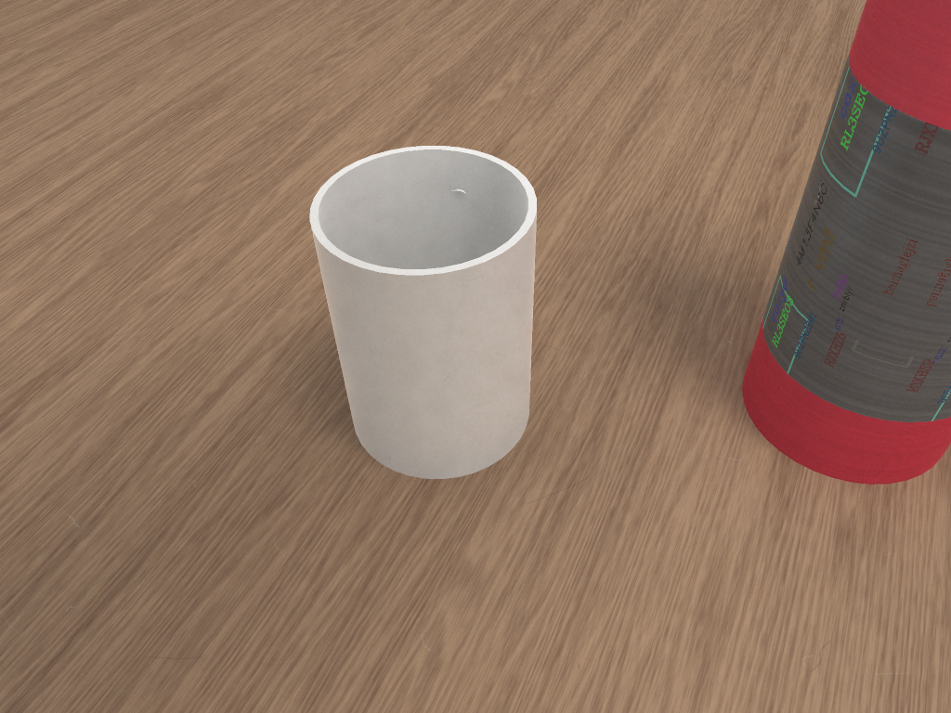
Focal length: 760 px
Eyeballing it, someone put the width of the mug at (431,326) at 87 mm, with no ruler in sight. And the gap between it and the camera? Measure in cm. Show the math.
Actual size: about 7.6 cm
Endpoints: (330, 312), (532, 312)
Size in the image = 532 - 330 = 202 px
Distance = focal length * actual size / size in the image = 760 * 7.6 / 202 = 28.6 cm
